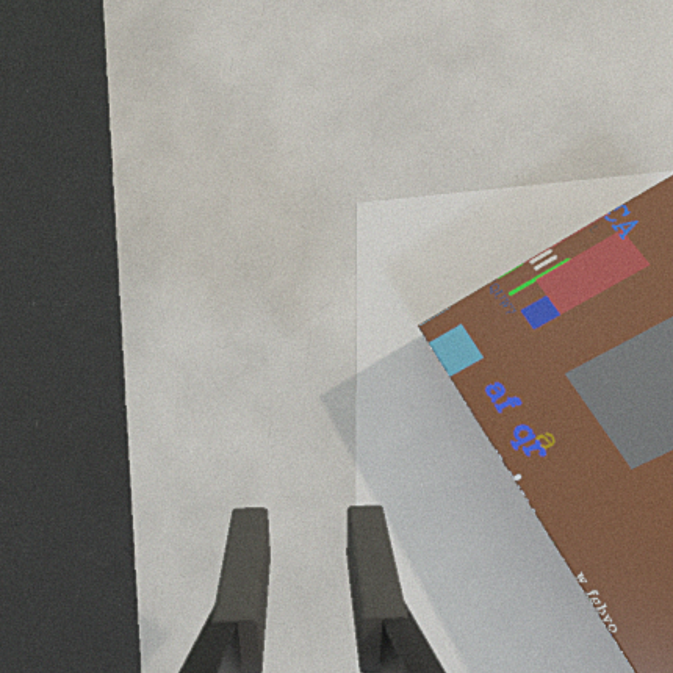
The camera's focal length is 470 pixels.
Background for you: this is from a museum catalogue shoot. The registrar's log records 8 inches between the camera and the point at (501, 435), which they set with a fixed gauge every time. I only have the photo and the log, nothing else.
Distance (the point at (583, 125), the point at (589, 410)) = 6 inches
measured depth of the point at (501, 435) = 8 inches
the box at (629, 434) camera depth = 8 inches
